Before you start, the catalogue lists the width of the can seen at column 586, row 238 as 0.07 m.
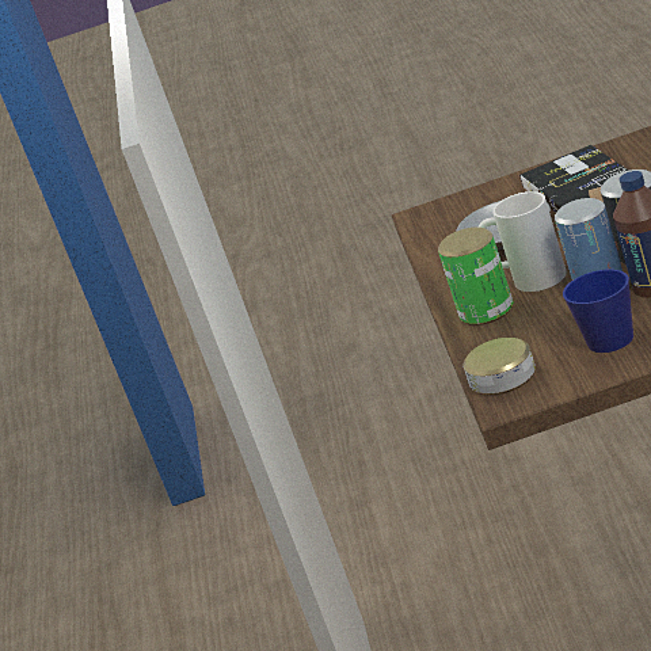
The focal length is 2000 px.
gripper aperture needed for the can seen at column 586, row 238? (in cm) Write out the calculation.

Physical size = 7.0 cm, as given
So the width is 7.0 cm.
